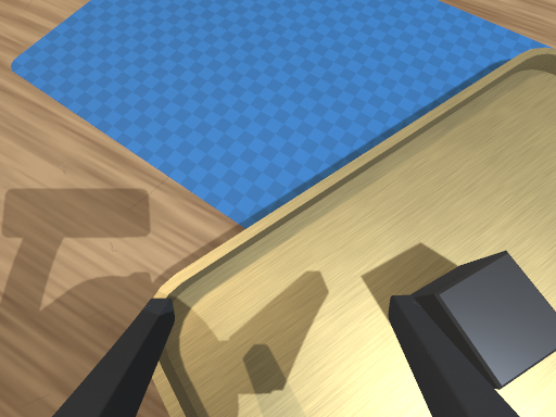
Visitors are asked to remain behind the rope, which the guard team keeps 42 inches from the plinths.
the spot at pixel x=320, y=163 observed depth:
6.8 inches
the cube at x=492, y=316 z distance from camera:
4.3 inches
